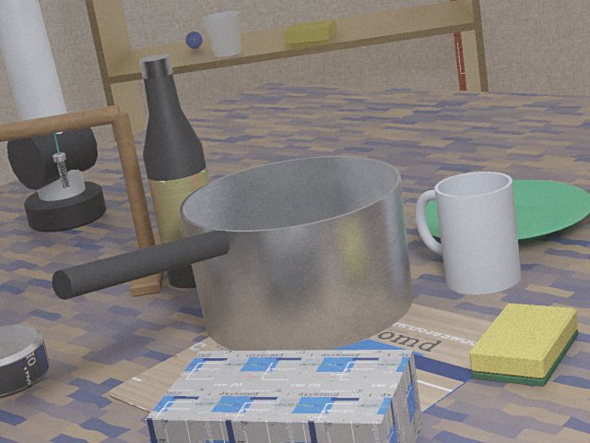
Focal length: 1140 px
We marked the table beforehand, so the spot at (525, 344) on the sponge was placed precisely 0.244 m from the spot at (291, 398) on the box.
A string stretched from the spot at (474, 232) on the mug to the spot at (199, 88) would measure 2.791 m.
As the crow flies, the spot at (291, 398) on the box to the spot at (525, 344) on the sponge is 0.244 m.
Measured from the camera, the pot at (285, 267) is 1.118 m away.
